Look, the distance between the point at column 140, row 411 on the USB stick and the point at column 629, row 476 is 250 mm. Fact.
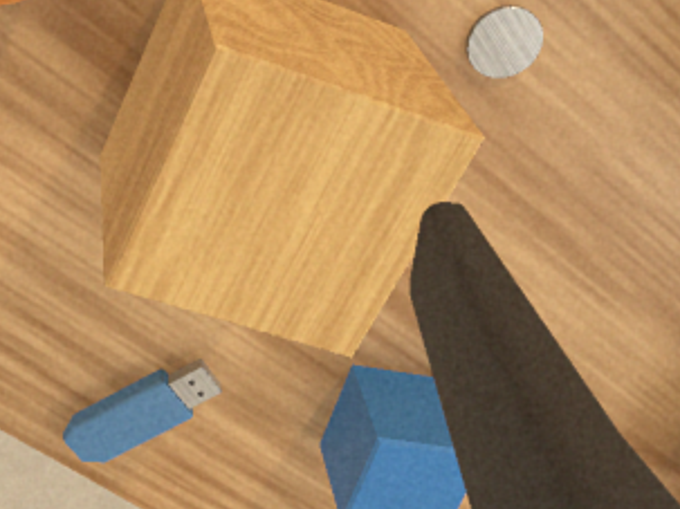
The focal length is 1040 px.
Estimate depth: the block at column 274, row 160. 217 mm
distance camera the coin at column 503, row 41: 281 mm
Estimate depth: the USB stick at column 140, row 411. 319 mm
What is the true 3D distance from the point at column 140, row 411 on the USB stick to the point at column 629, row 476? 250 mm
